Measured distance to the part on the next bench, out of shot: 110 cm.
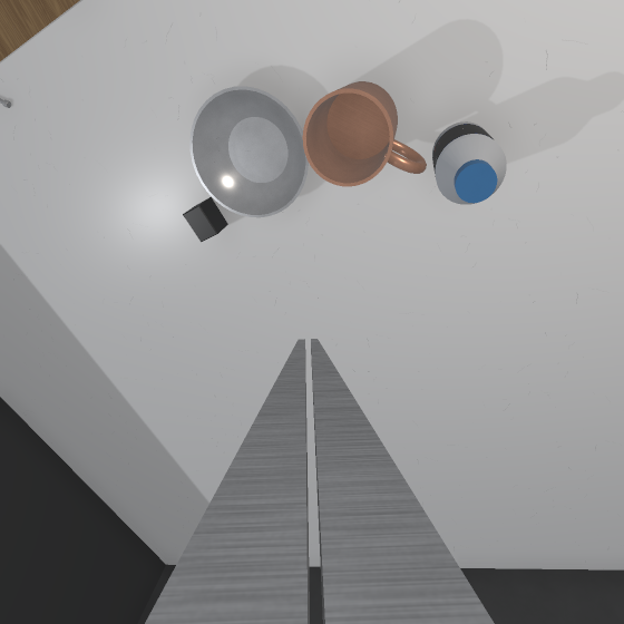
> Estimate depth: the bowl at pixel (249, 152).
44.9 cm
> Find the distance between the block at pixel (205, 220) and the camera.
47.1 cm
